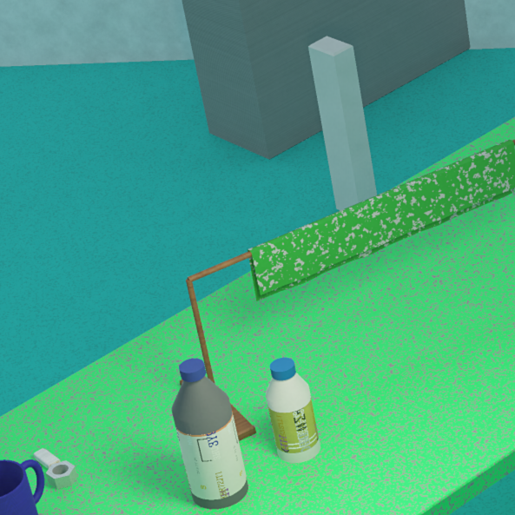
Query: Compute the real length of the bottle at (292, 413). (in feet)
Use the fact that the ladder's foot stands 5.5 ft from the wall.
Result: Maybe 0.4 ft.
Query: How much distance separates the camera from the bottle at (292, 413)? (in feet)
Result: 8.5 ft or so.
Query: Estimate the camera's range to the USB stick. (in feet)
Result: Close to 8.9 ft.
